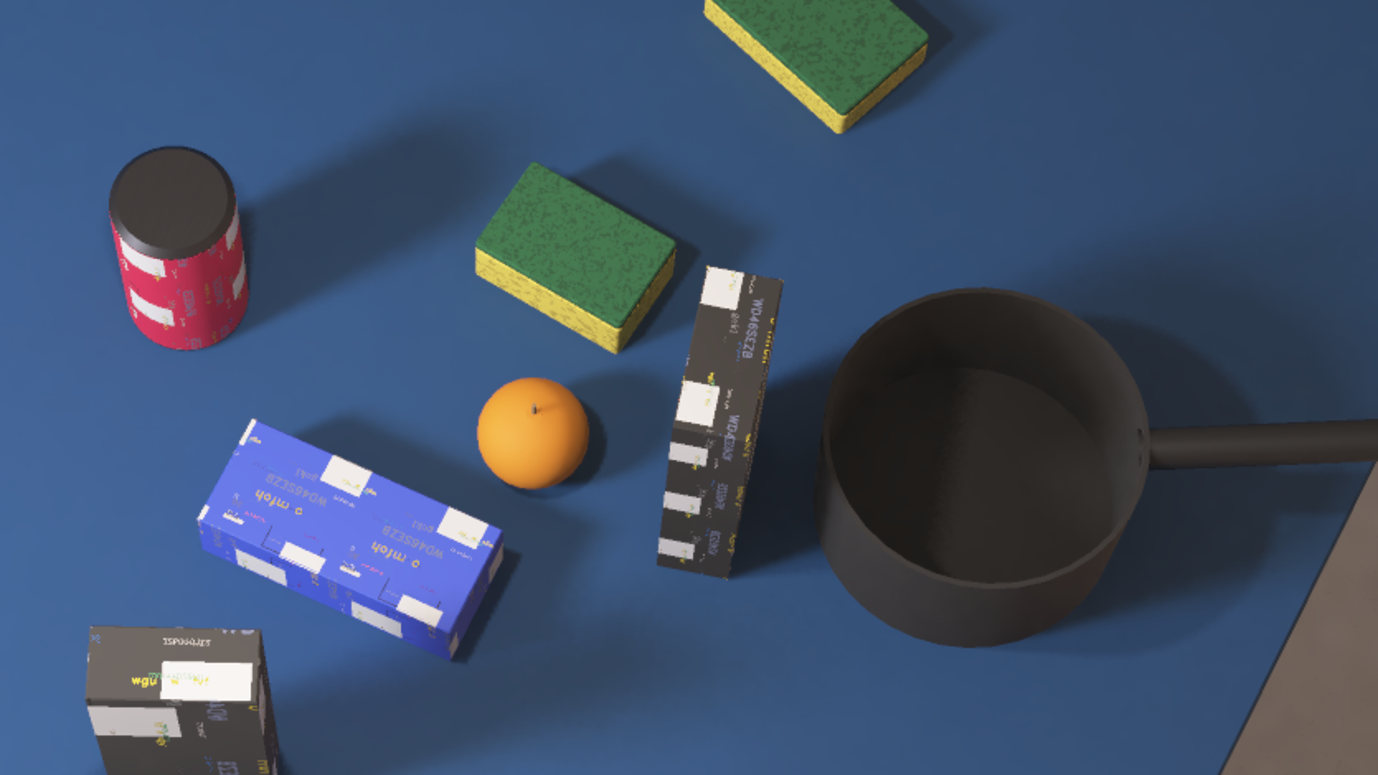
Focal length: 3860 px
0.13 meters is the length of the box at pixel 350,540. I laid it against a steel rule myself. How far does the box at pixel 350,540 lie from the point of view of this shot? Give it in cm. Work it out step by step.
True size = 13.0 cm, as given
Edges: (220, 480), (482, 598)
Size in the image = sqrt((482 - 220)**2 + (598 - 480)**2) = 287 px
Depth = focal length * true size / size in the image = 3860 * 13.0 / 287 = 174.8 cm
